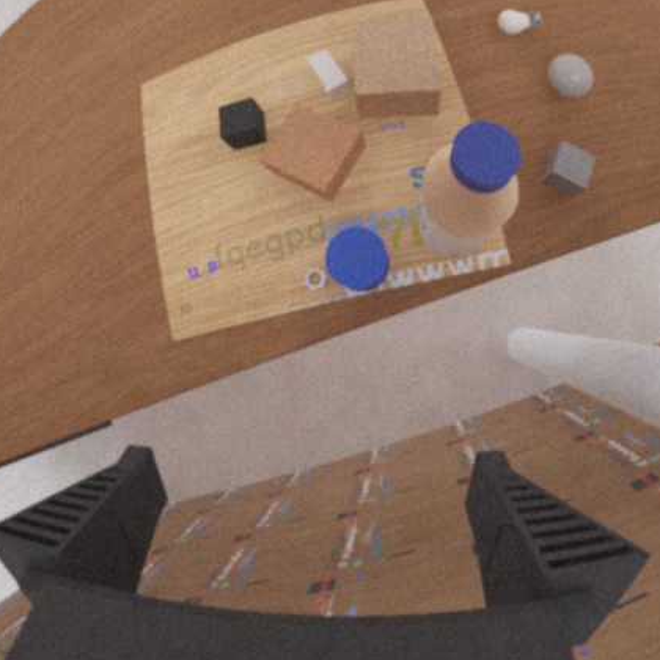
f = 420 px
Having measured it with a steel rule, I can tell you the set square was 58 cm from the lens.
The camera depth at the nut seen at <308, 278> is 34 cm.
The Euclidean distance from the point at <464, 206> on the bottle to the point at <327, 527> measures 67 cm.
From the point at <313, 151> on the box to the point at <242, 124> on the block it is 7 cm.
